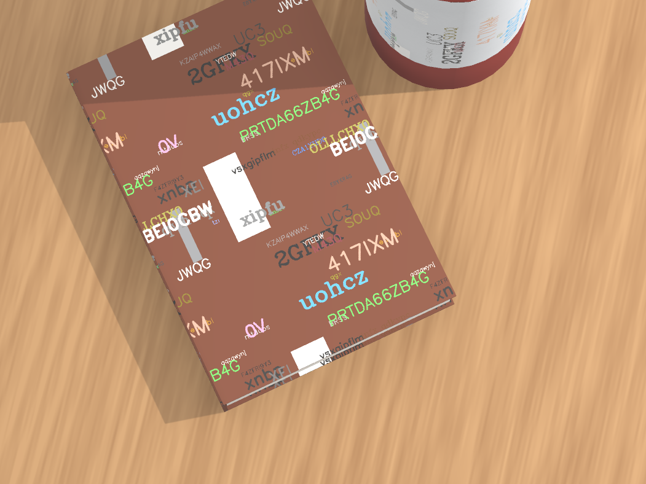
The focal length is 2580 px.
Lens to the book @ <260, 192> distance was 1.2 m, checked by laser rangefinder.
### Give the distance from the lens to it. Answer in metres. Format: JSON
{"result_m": 1.2}

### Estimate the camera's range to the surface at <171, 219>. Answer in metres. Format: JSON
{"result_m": 1.198}

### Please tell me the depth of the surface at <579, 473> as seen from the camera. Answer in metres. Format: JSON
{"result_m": 1.199}

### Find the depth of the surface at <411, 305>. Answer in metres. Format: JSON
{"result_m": 1.19}

